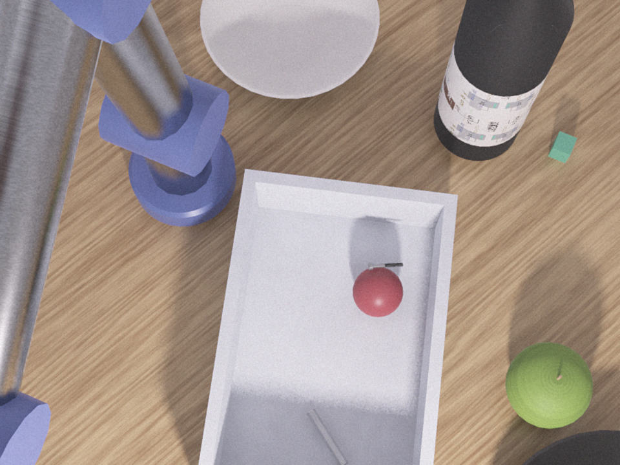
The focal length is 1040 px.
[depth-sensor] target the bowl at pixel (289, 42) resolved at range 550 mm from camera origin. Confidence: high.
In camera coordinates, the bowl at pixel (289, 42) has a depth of 550 mm.
